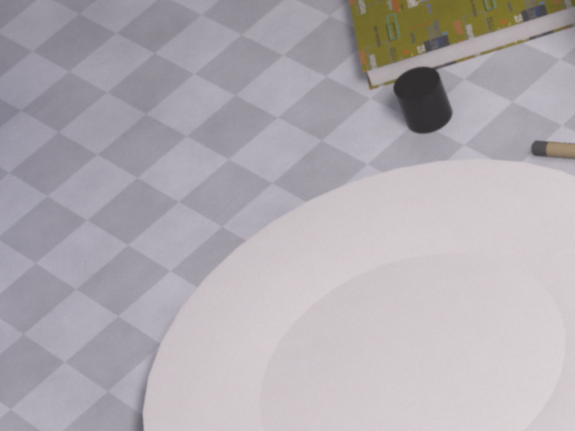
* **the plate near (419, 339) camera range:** 128 cm.
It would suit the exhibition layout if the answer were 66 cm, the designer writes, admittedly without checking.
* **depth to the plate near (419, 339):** 128 cm.
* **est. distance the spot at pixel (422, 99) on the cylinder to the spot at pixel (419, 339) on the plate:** 15 cm.
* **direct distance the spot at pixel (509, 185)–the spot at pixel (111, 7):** 33 cm.
